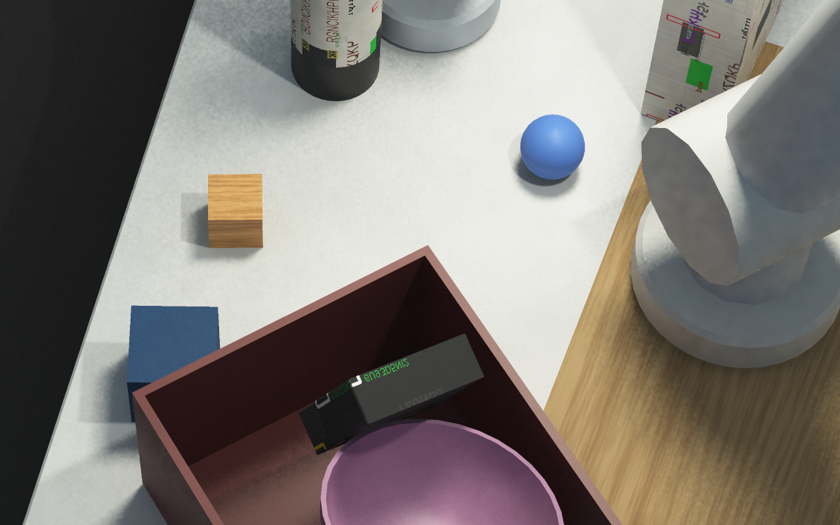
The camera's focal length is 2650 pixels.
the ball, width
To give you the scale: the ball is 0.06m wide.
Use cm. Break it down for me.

True span = 6.0 cm (as stated)
So the width is 6.0 cm.
